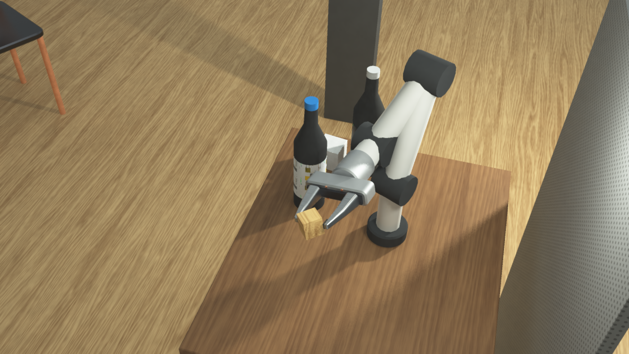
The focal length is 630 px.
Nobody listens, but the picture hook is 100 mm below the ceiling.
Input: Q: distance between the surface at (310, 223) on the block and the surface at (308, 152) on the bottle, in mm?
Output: 312 mm
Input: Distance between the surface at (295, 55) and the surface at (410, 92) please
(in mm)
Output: 2420 mm
